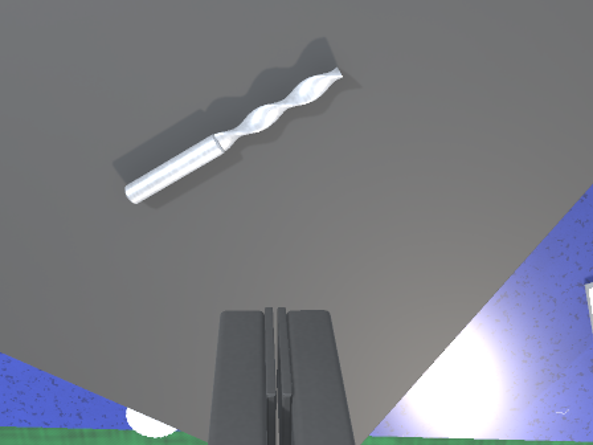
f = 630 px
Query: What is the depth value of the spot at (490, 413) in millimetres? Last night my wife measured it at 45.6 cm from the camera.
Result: 456 mm, going by the figure you gave.
